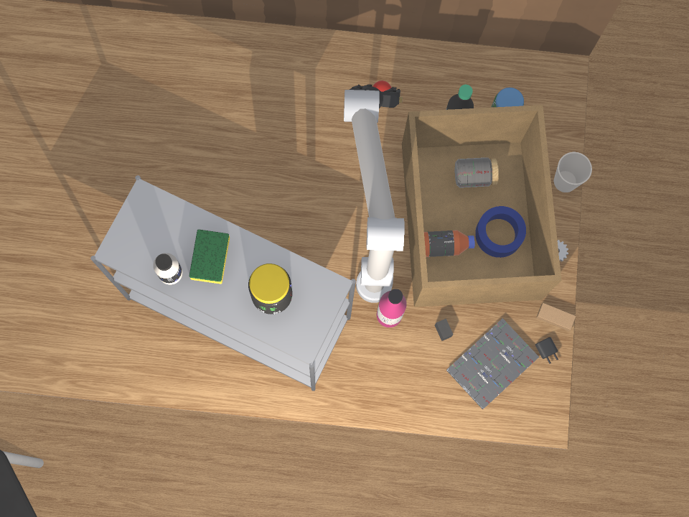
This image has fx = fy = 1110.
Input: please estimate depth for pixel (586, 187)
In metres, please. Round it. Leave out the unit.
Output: 3.5
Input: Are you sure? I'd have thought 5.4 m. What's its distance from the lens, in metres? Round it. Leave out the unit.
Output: 3.5
